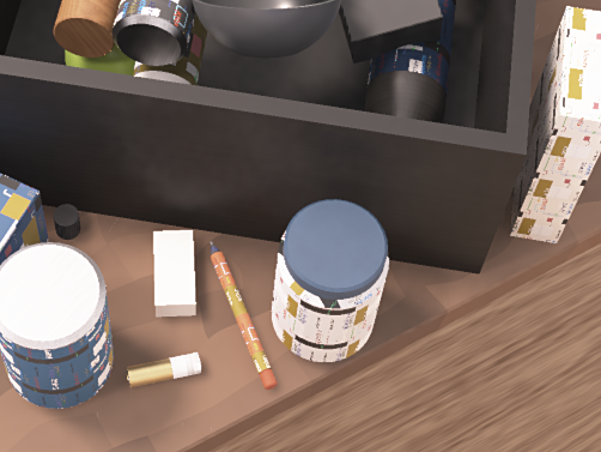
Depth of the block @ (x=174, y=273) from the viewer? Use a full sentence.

The depth of the block @ (x=174, y=273) is 38.8 inches.

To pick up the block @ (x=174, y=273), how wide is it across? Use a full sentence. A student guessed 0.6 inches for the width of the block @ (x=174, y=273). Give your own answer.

The span of the block @ (x=174, y=273) from edge to edge is 1.1 inches.

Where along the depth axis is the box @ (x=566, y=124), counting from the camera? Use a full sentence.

Relative to the camera, the box @ (x=566, y=124) sits at a depth of 35.6 inches.

